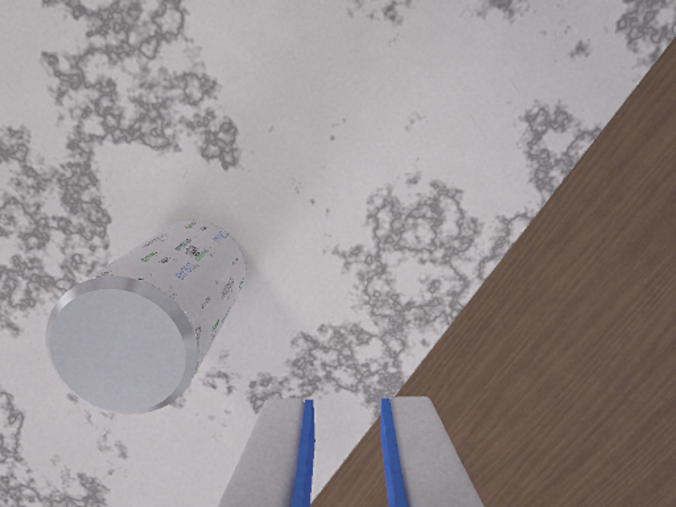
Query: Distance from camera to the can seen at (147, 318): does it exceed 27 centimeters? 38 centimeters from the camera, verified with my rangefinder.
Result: yes
